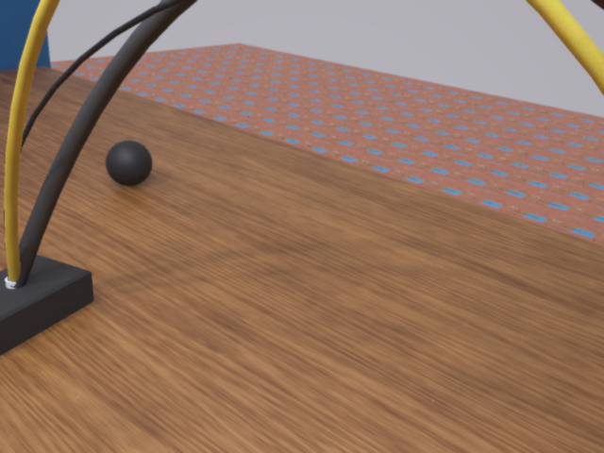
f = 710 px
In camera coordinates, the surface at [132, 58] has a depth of 44 centimetres.
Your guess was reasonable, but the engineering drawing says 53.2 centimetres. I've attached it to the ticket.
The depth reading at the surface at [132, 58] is 53.2 centimetres.
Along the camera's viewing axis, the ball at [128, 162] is 92.3 centimetres out.
